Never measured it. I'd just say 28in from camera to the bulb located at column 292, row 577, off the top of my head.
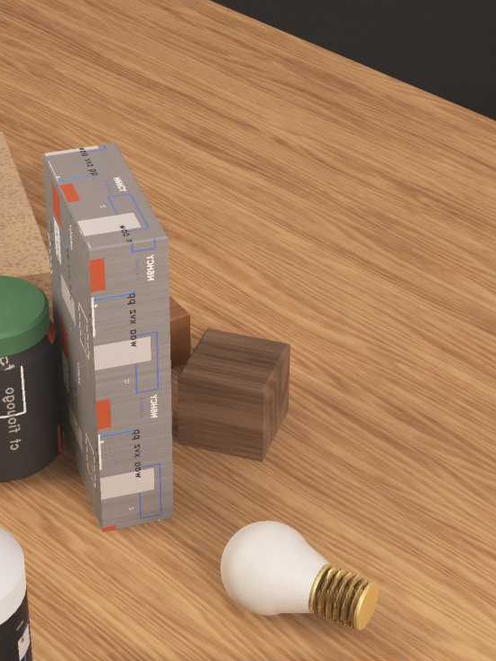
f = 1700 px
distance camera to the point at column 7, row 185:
44in
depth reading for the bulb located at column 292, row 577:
32.2in
